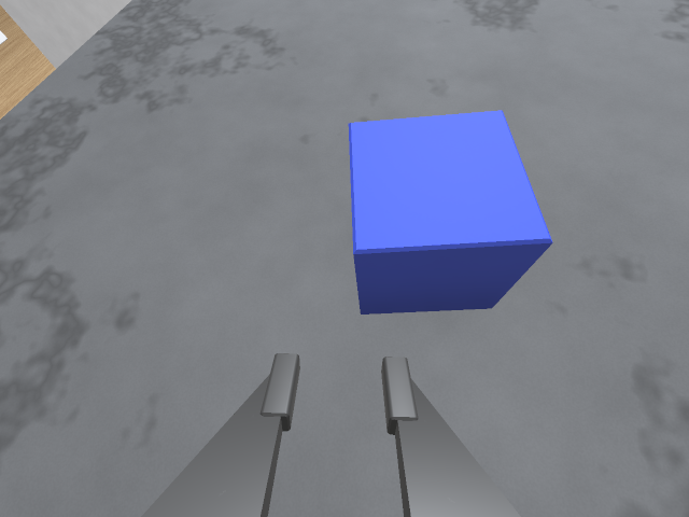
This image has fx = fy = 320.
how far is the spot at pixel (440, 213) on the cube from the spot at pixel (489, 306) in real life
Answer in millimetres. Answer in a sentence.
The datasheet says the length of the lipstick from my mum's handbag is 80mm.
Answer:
The Euclidean distance from the spot at pixel (440, 213) on the cube to the spot at pixel (489, 306) measures 58 millimetres.
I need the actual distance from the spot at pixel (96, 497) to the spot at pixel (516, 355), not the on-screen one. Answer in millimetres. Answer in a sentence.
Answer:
The distance from the spot at pixel (96, 497) to the spot at pixel (516, 355) is 160 millimetres.
